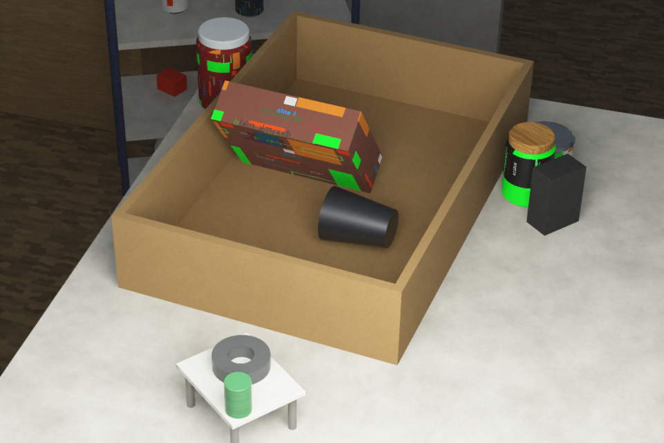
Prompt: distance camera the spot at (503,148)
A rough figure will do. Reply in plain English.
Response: The depth of the spot at (503,148) is 216 cm.

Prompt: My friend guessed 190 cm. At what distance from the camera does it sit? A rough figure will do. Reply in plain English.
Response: The z-distance from the camera to the spot at (503,148) is 216 cm.

